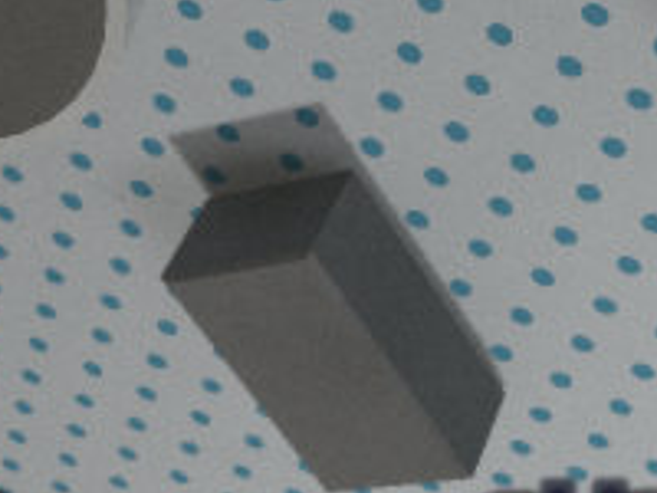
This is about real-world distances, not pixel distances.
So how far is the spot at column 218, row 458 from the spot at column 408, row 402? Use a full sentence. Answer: As the crow flies, the spot at column 218, row 458 to the spot at column 408, row 402 is 0.106 m.
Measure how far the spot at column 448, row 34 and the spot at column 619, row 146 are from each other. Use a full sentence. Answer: Going straight from the spot at column 448, row 34 to the spot at column 619, row 146 covers 0.041 m.
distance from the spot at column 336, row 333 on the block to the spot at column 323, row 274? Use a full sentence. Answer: The spot at column 336, row 333 on the block and the spot at column 323, row 274 are 0.017 m apart.
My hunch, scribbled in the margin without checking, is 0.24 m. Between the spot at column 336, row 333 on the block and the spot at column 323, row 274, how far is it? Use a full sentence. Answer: The distance from the spot at column 336, row 333 on the block to the spot at column 323, row 274 is 0.017 m.
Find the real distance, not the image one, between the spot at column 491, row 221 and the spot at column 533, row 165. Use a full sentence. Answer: From the spot at column 491, row 221 to the spot at column 533, row 165 it is 0.021 m.
